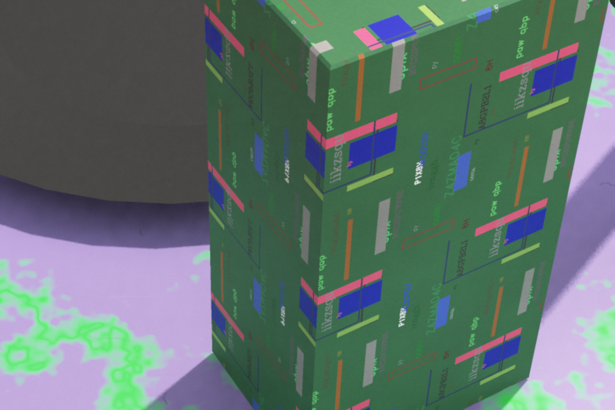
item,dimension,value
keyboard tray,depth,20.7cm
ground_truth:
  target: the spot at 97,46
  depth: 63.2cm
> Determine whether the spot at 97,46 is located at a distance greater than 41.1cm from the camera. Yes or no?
Yes
